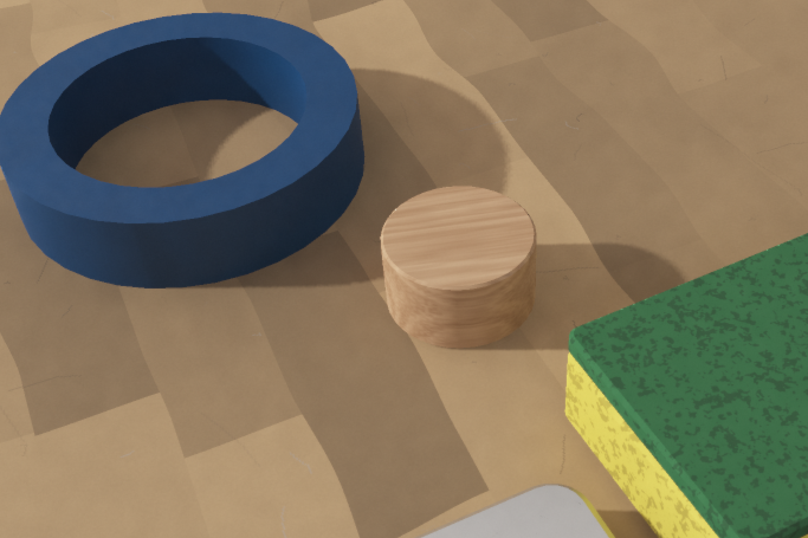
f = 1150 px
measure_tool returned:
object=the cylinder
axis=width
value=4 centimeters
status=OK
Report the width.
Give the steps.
True size = 4.0 cm (from the question)
There's nothing to calculate: the width is 4.0 cm.
